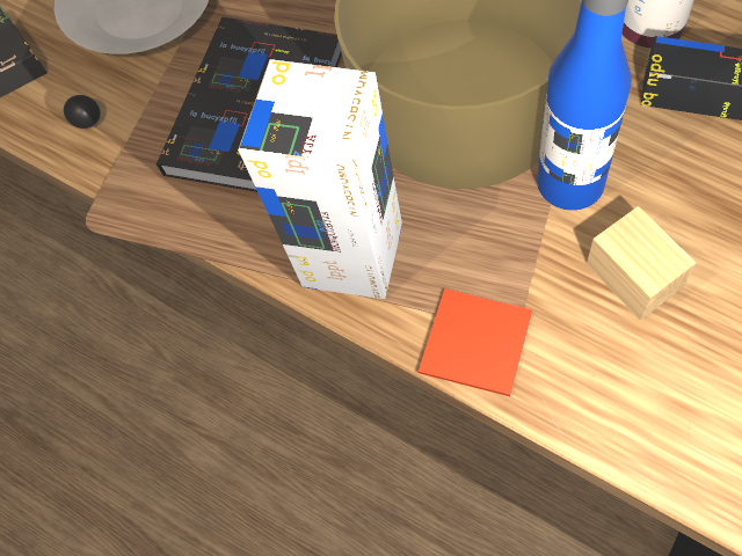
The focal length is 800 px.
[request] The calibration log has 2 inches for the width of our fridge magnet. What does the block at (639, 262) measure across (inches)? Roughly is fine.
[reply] 3 inches
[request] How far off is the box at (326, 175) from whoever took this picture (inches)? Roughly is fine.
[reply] 19 inches
